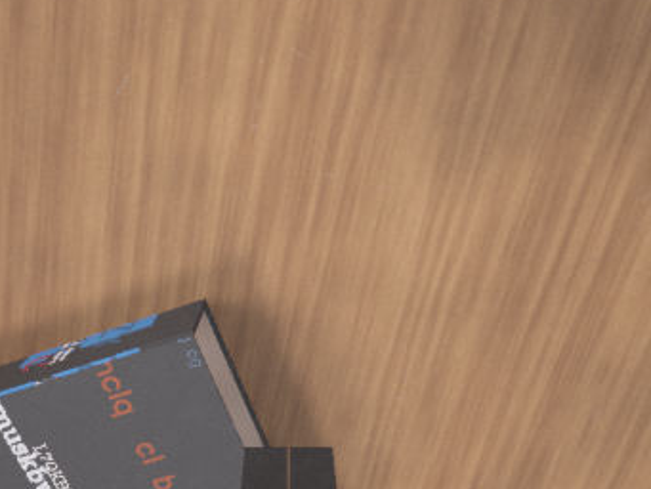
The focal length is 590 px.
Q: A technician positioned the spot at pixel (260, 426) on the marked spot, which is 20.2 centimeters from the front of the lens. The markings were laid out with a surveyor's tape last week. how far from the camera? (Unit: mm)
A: 202 mm
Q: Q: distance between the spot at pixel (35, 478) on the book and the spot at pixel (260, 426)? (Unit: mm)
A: 73 mm
